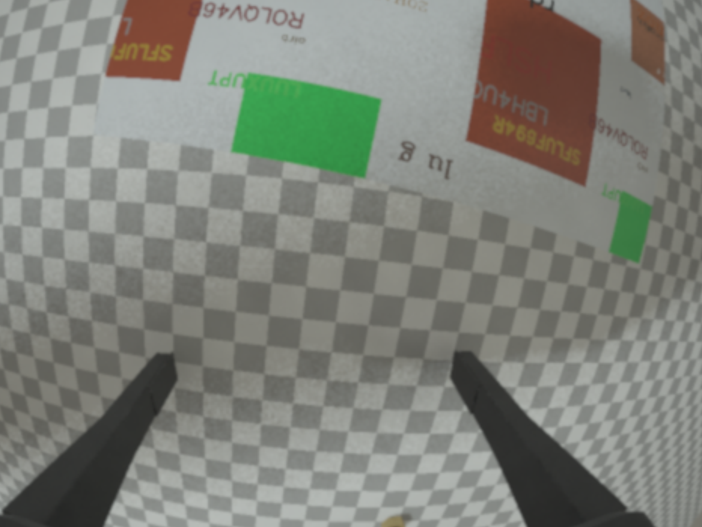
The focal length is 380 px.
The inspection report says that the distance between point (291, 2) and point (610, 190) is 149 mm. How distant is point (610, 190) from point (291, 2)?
Using the given value, 149 mm.
